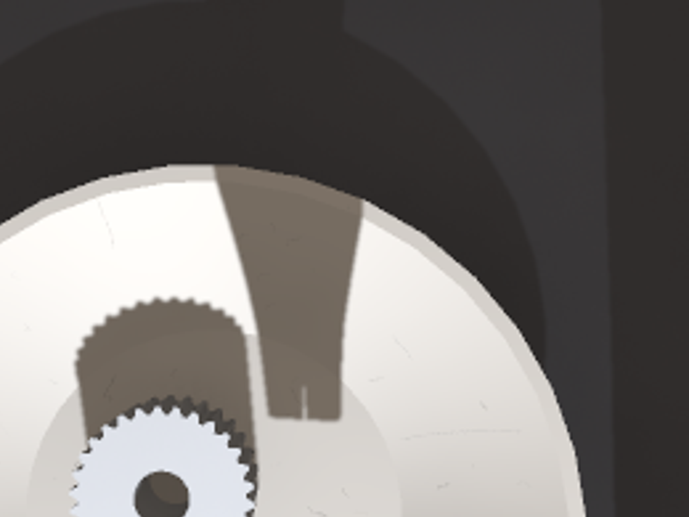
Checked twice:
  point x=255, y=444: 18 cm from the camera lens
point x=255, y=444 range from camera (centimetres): 18
